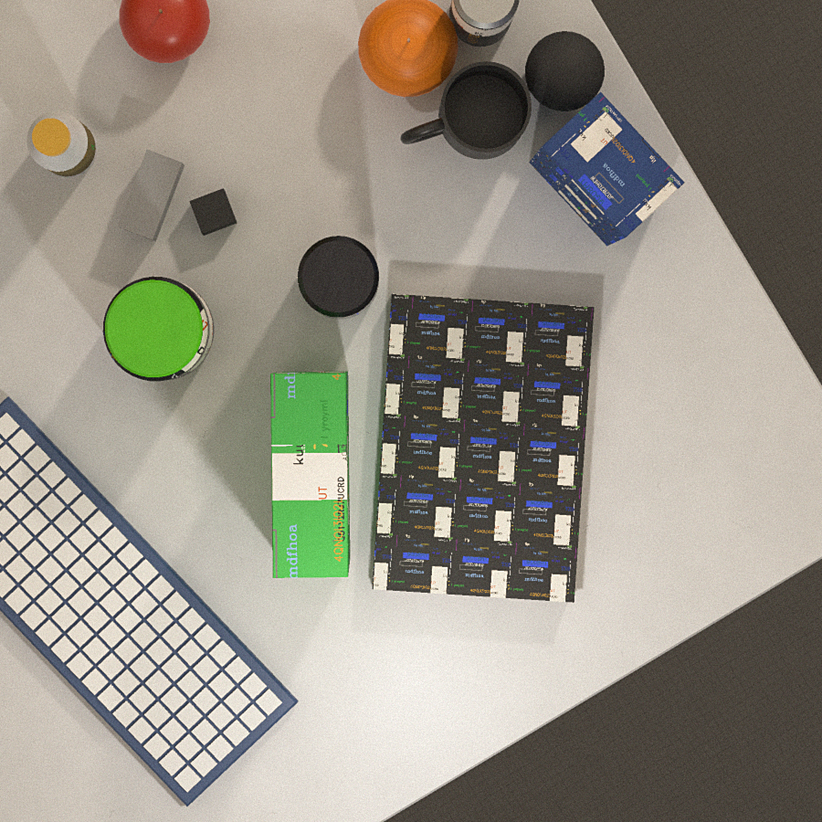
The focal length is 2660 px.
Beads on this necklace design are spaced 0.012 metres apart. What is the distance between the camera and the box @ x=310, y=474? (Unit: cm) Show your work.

True size ≈ 16.0 cm
Opposite edges: (309, 372), (311, 577)
Size in the image = √((311 − 309)² + (577 − 372)²) = 205 px
Distance from the camera = focal length × true size ÷ size in the image = 2660 × 16.0 ÷ 205 = 207.6 cm
